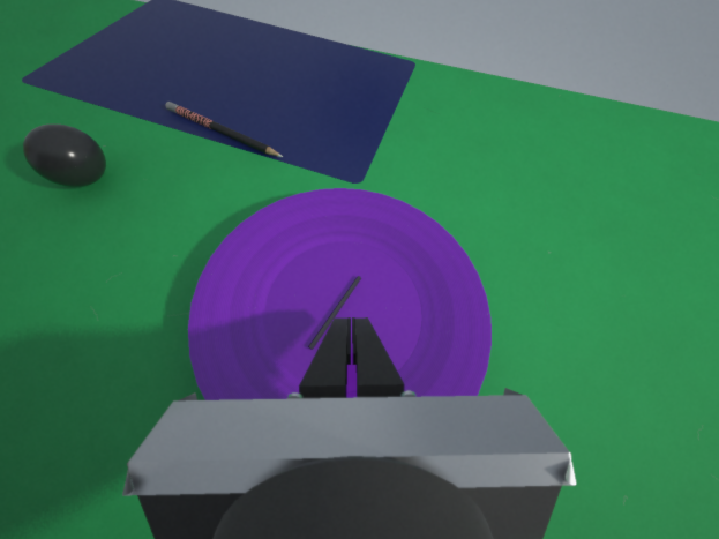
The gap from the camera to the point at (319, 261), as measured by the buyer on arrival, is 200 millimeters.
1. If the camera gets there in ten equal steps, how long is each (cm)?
2 centimetres
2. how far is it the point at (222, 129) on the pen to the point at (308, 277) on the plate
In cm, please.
around 16.3 centimetres
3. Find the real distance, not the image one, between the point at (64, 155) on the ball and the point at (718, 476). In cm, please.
around 43.6 centimetres
